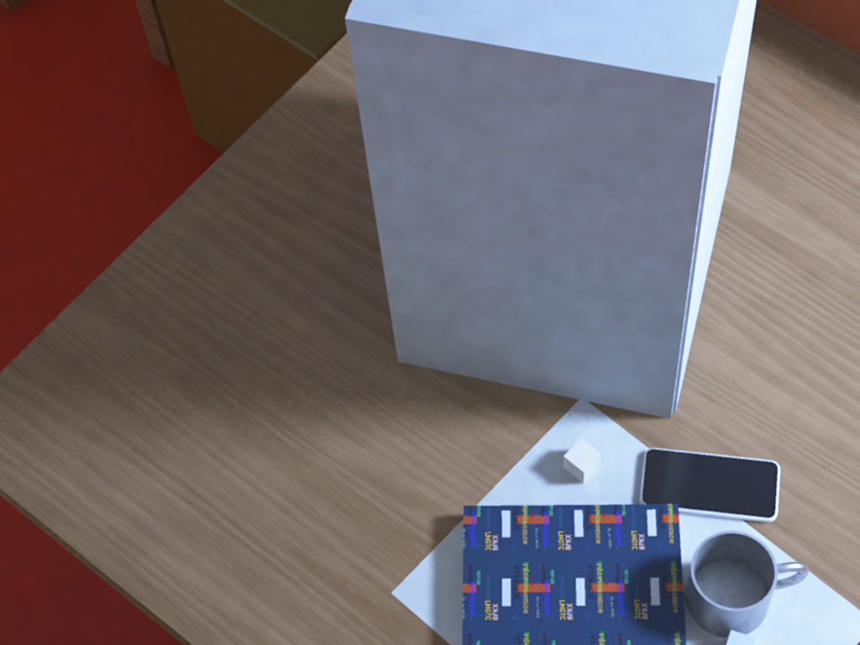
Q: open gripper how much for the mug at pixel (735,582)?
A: 0.11 m
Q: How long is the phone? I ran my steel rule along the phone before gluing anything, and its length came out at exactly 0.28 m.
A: 0.28 m
